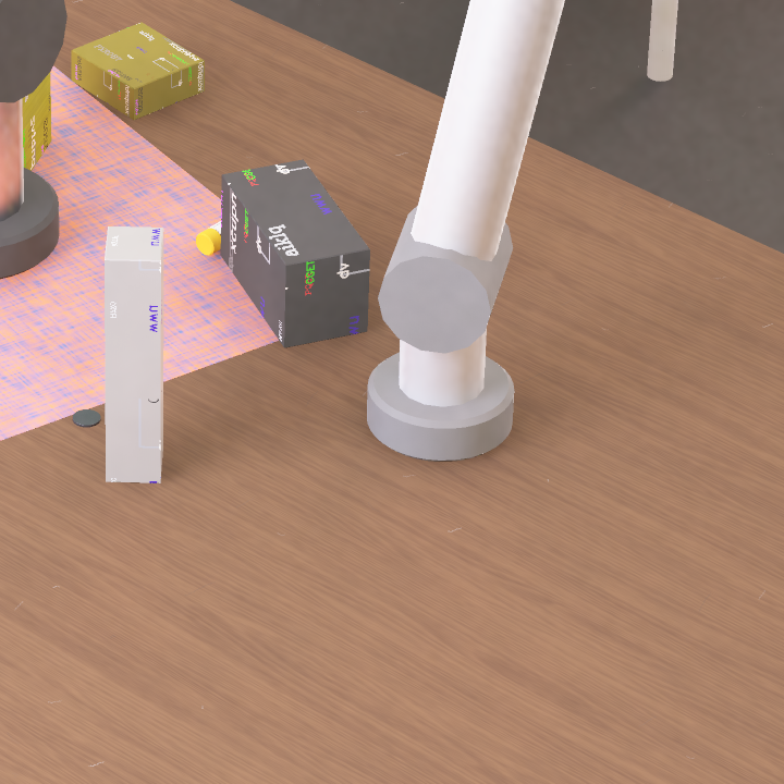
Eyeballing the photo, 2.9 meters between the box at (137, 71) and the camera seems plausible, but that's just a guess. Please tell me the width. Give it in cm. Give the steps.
Distance: about 359.5 cm
Edge pixels: (89, 90), (188, 50)
Apparent size = sqrt((188 - 89)^2 + (90 - 50)^2) = 107 px
Focal length: about 4510 px
Physical size = distance * apparent size / focal length = 359.5 * 107 / 4510 = 8.5 cm
